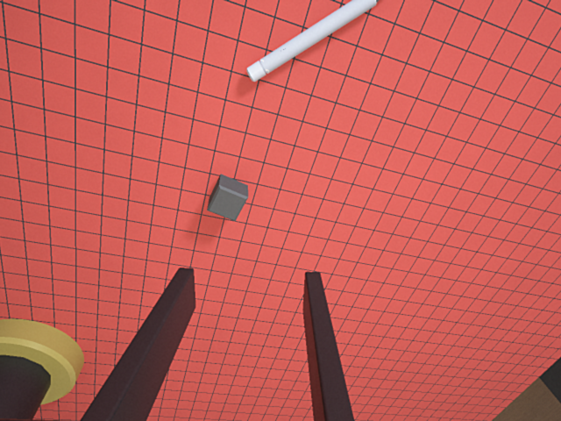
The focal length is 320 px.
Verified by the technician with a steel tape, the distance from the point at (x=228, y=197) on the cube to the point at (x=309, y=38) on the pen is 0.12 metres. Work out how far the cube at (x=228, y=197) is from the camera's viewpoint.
0.24 metres.
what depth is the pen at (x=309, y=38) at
0.205 metres.
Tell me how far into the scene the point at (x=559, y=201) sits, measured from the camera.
0.304 metres.
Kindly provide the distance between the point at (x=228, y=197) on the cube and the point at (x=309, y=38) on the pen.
0.12 metres.
